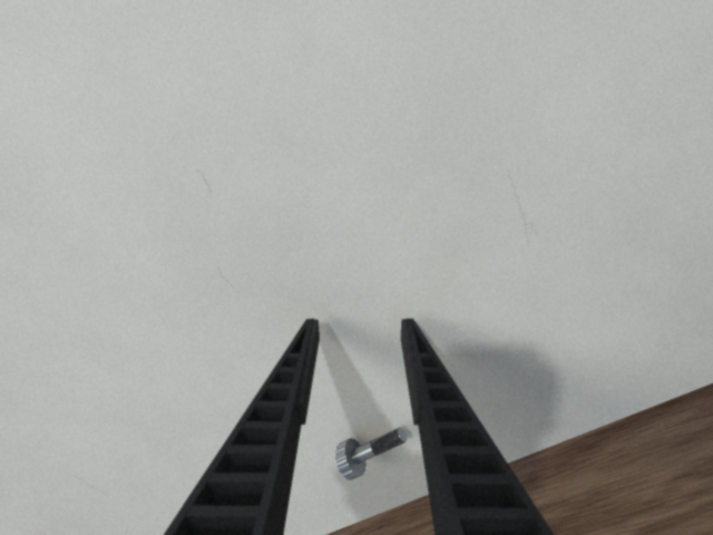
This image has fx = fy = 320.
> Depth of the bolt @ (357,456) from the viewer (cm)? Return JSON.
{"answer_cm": 12.9}
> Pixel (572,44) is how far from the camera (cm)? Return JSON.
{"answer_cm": 7.1}
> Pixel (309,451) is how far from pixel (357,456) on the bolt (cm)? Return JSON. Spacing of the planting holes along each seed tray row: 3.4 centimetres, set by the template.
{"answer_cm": 2.7}
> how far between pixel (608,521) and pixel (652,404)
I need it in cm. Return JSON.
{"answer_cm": 28.7}
